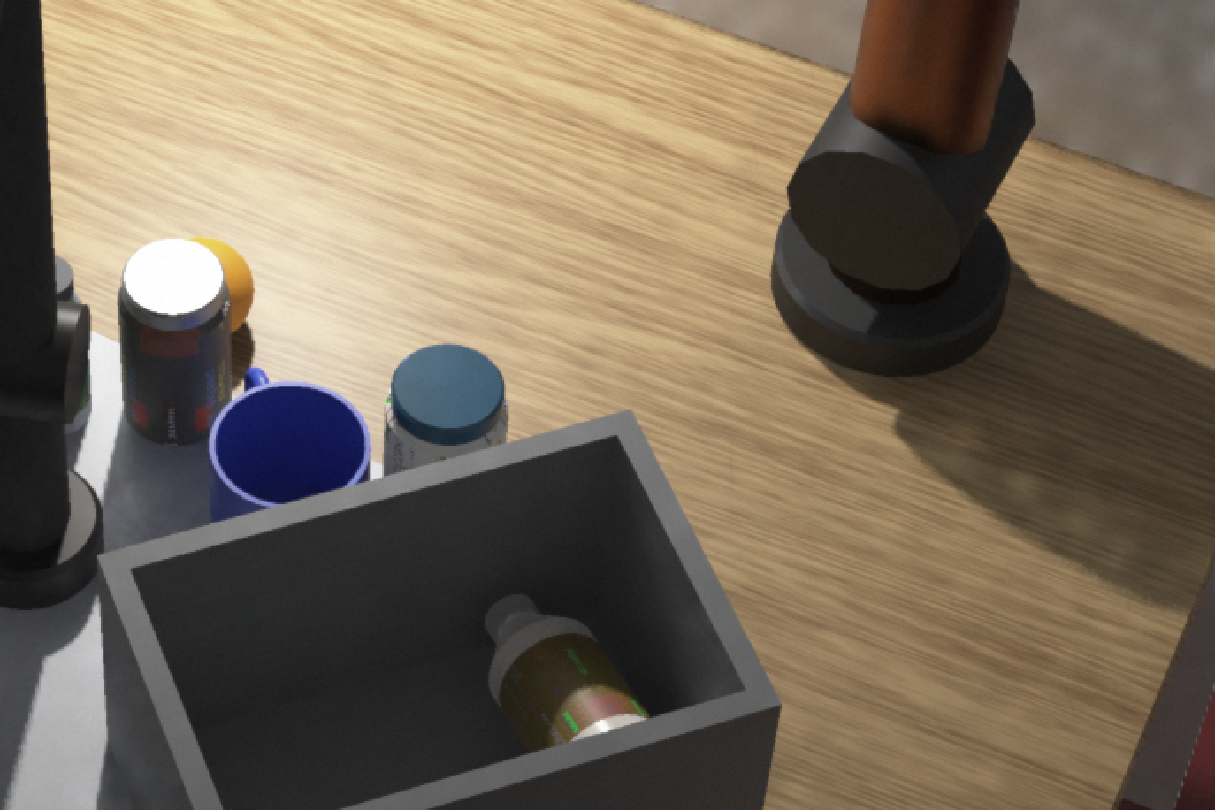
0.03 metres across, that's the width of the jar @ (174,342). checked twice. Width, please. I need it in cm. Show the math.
Real span = 3.0 cm (as stated)
So the width is 3.0 cm.
